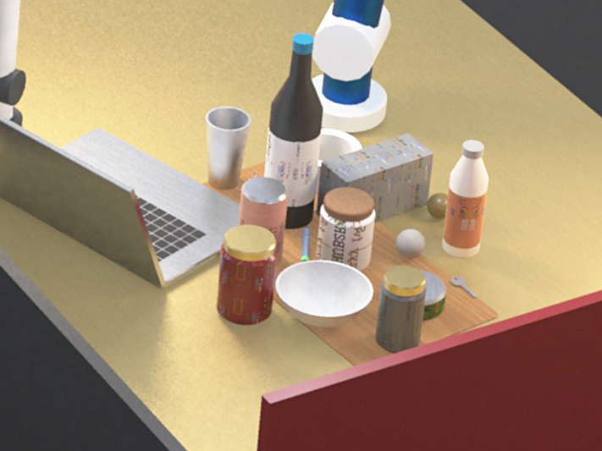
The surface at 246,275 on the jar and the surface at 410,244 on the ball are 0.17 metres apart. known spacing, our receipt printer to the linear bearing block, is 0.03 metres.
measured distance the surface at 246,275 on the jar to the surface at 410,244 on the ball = 0.17 metres
